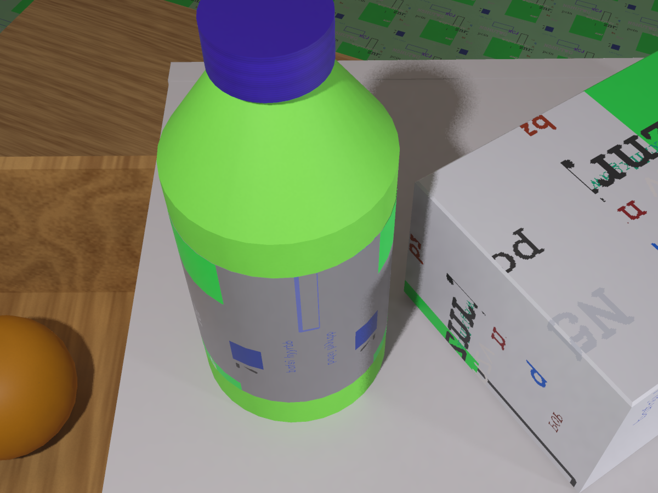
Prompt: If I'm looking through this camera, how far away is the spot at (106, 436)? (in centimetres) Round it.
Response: 44 cm

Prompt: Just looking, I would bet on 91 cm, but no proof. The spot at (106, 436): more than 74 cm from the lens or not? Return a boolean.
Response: False

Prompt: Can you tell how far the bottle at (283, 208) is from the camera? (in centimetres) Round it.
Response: 20 cm

